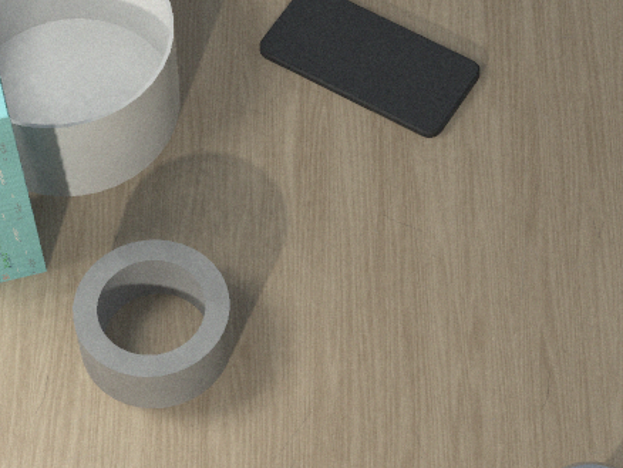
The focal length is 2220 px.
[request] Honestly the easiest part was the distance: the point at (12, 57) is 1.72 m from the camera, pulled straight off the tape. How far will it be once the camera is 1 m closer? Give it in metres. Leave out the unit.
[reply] 0.72
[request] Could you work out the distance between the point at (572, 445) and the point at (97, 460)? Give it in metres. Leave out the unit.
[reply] 0.33
